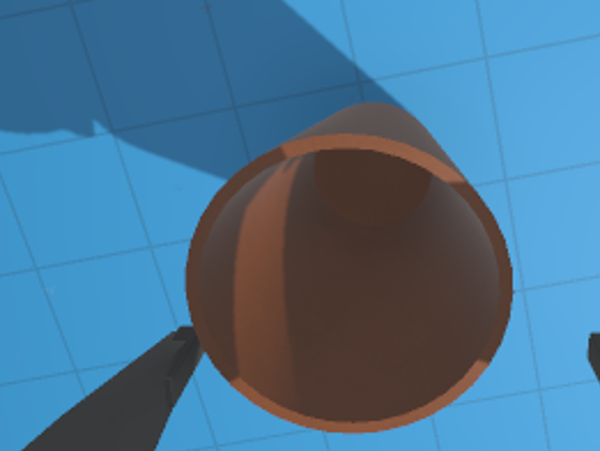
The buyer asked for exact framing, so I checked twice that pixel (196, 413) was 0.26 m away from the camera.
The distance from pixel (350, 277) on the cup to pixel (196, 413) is 0.11 m.
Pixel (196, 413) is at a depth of 0.26 m.
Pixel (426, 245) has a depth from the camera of 0.19 m.
